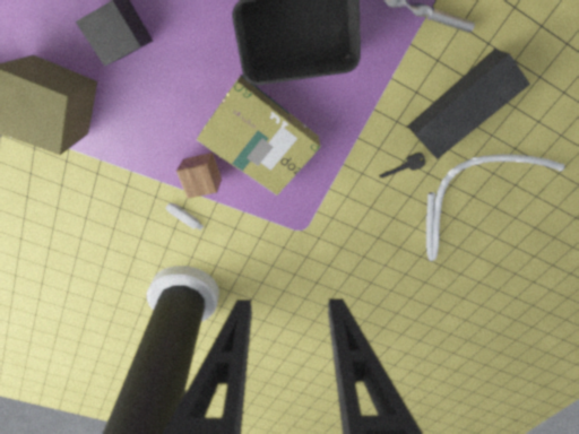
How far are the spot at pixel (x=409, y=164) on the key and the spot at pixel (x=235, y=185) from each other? About 19.3 centimetres
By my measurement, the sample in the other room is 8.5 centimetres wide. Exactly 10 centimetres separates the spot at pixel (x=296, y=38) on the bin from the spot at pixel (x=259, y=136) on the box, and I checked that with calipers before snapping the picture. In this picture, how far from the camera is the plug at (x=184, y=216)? About 46 centimetres
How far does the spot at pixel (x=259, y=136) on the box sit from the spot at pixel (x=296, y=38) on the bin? 10 centimetres
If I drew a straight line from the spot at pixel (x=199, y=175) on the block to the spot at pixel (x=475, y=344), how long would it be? About 51.9 centimetres
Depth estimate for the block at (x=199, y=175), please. About 40 centimetres
